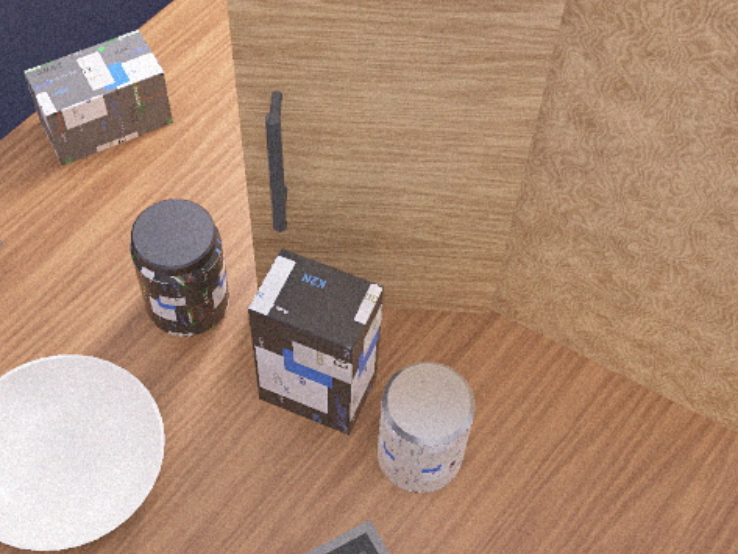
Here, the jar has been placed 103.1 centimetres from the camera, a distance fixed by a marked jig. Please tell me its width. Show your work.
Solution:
Distance from the camera = 103.1 cm (from the question)
Opposite edges: (137, 274), (223, 260)
Span in the image = √((223 - 137)² + (274 - 260)²) = 87 px
Focal length ≈ 1130 px
Physical span = distance from the camera · span in the image / focal length = 103.1 · 87 / 1130 = 7.9 cm
